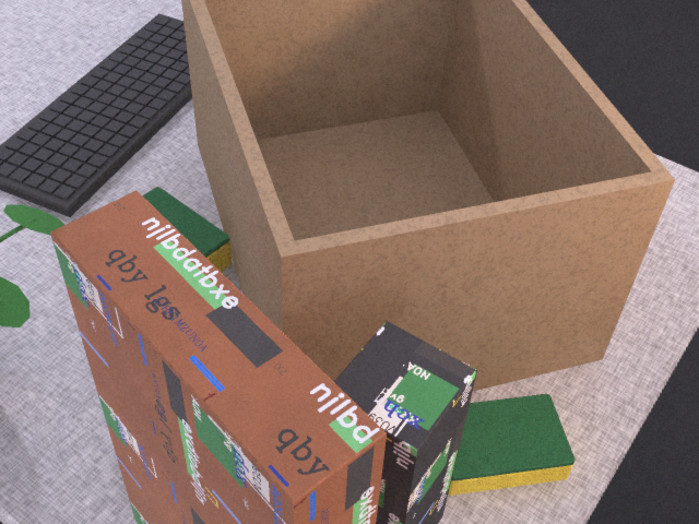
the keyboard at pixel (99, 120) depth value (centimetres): 100
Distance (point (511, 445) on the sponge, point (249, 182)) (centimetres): 29.6
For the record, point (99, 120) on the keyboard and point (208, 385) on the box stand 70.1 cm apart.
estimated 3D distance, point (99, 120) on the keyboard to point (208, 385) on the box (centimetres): 70.1
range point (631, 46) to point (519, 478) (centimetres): 250.9
